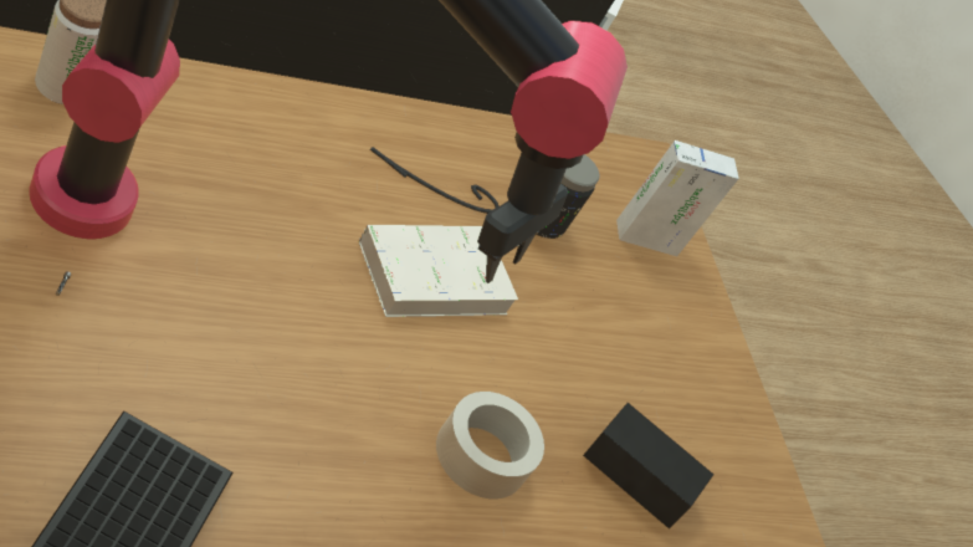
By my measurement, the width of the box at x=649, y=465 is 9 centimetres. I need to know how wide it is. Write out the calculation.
True size ≈ 9.0 cm (given)
So the width is 9.0 cm.
